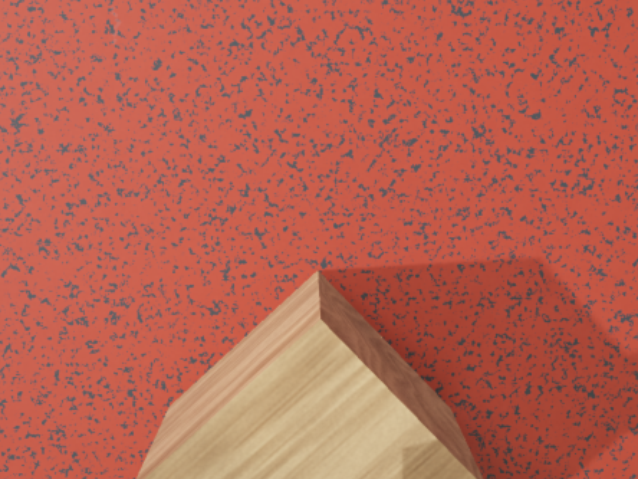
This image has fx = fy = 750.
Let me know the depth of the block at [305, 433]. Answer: 5.7 in
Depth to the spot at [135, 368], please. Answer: 7.4 in
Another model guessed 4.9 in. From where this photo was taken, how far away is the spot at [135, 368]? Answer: 7.4 in
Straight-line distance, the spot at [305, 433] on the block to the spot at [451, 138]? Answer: 3.1 in
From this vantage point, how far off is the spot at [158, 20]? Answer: 6.8 in
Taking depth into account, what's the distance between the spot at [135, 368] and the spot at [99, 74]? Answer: 2.8 in
